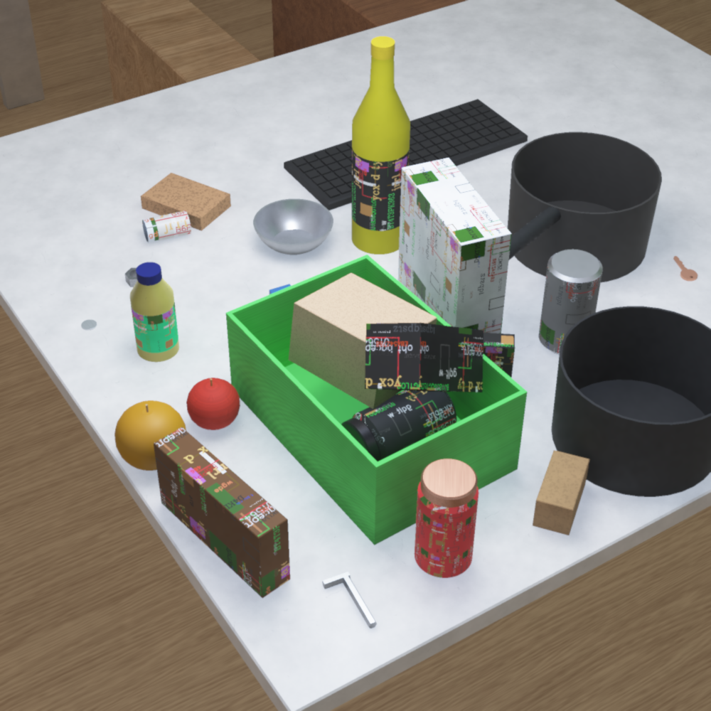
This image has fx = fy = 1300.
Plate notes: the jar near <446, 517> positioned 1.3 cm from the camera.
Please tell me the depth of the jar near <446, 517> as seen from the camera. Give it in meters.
About 1.3 m, going by the photo. Is 1.3 cm a typo?
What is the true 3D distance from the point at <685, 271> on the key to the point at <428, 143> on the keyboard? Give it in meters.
0.45 m
